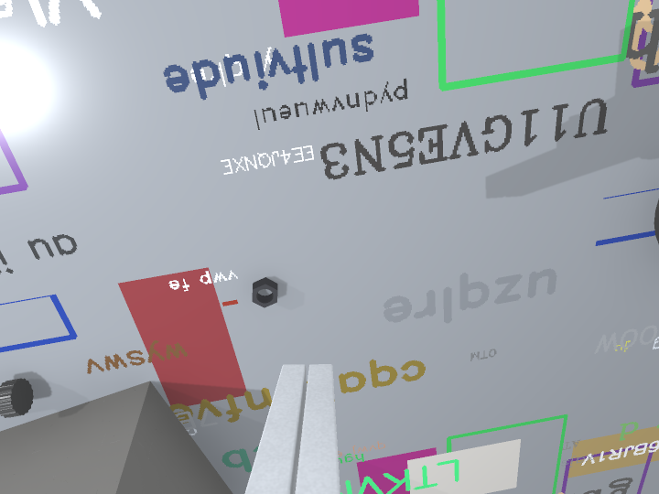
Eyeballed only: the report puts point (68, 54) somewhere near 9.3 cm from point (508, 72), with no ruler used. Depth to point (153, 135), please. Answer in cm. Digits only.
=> 20.3
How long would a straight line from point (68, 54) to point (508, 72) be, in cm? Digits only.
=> 18.3
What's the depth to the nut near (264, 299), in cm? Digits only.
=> 24.5
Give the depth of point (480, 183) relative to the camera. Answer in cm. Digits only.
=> 23.1
